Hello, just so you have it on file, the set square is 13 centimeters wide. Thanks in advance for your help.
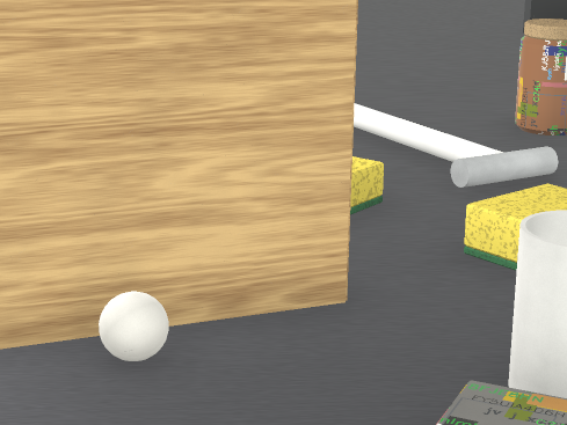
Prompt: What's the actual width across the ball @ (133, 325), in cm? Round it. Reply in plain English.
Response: Edge to edge, the ball @ (133, 325) spans 4 centimeters.

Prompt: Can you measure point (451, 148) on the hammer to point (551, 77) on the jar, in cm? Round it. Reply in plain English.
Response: Taking depth into account, point (451, 148) on the hammer and point (551, 77) on the jar are 19 centimeters apart.

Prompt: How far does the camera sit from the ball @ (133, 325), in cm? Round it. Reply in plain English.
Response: The distance from the camera to the ball @ (133, 325) is 78 centimeters.

